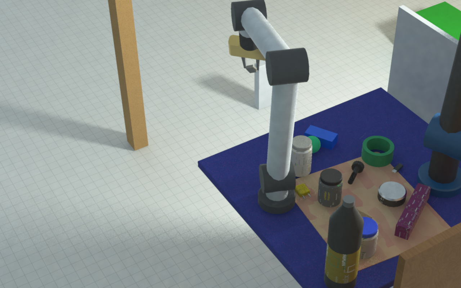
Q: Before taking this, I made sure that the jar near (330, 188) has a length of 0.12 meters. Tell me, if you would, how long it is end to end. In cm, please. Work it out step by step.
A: Physical size = 12.0 cm, as given
No estimate is needed, so the answer is 12.0 cm.
